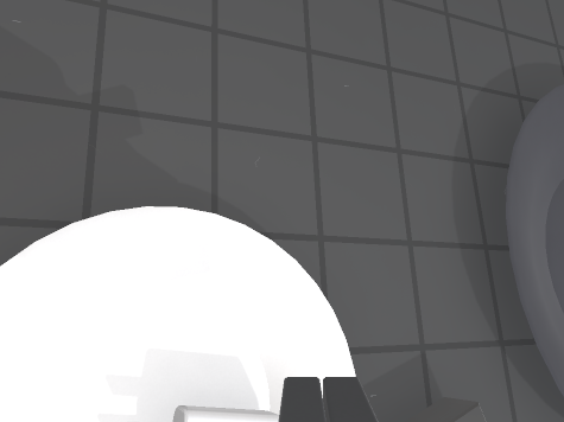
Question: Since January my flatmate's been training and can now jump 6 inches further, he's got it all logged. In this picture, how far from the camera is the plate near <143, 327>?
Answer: 6.6 inches

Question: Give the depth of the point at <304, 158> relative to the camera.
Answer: 8.7 inches

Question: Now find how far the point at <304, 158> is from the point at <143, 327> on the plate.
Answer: 4.3 inches

